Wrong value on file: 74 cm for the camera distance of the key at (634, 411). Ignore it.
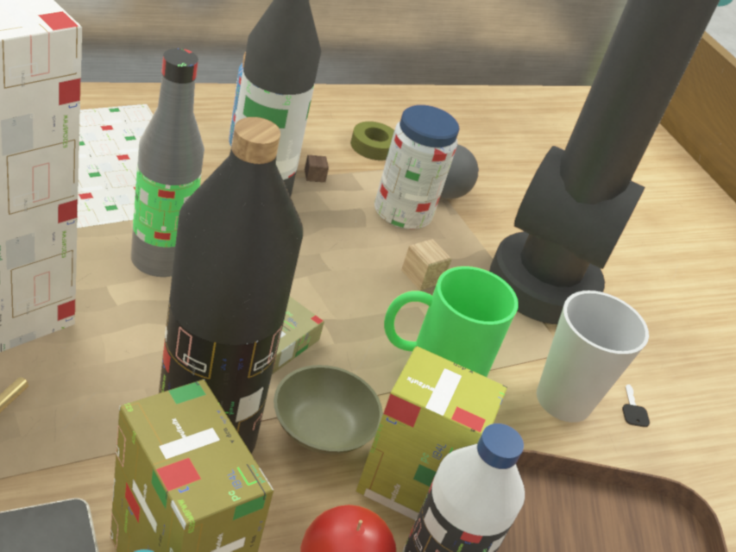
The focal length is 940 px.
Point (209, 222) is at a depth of 62.7 cm.
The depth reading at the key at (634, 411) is 94.3 cm.
